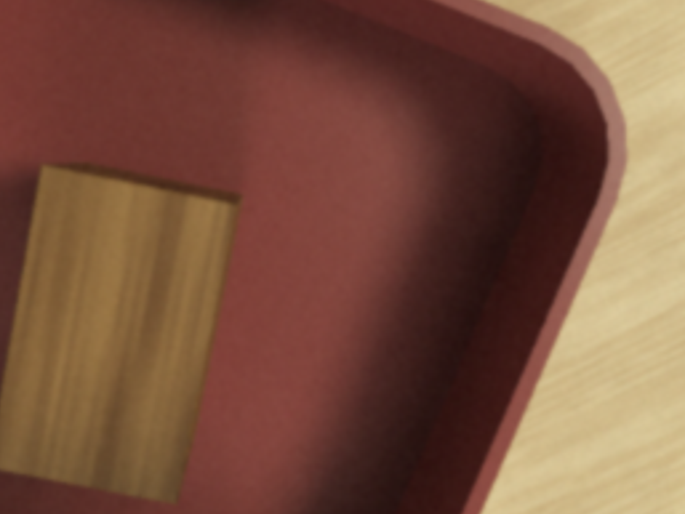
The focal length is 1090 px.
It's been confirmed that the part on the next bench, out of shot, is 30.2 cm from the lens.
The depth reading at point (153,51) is 26.3 cm.
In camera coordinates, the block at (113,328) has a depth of 21.4 cm.
